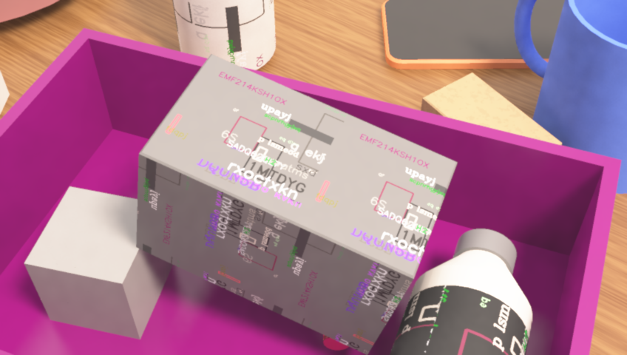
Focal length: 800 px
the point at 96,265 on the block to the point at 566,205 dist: 236 millimetres
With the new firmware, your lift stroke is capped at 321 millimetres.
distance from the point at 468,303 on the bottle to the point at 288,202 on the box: 92 millimetres
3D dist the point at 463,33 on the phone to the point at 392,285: 289 millimetres
